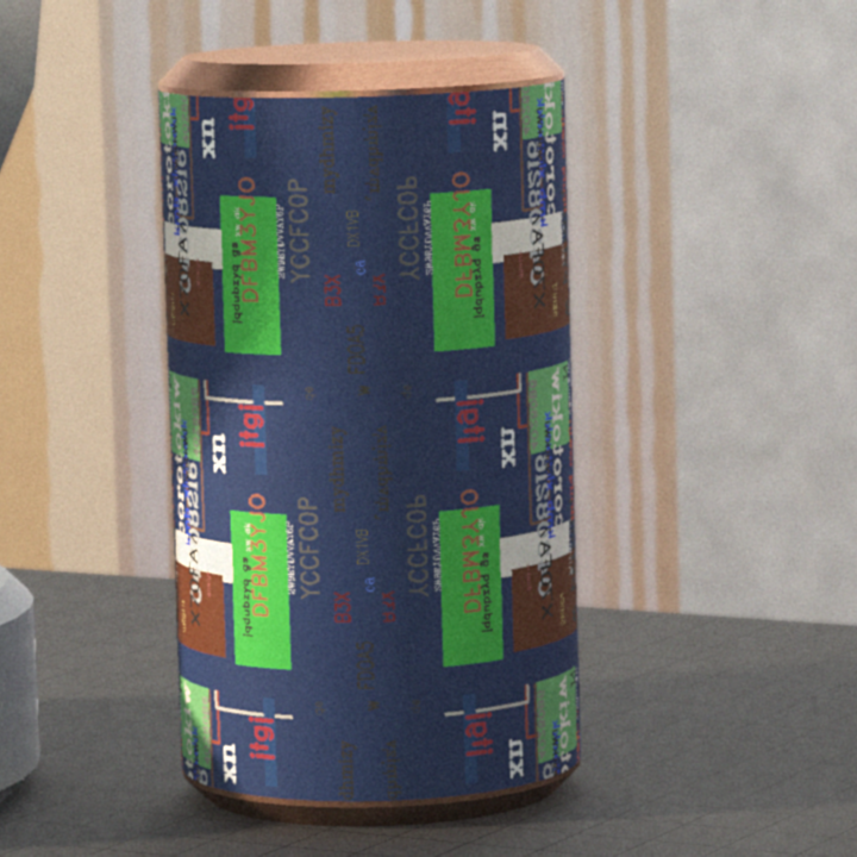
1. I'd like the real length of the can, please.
Roughly 0.127 m.
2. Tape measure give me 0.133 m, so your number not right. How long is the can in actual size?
0.133 m.
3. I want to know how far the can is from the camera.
Roughly 0.813 m.
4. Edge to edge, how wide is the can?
Roughly 0.068 m.
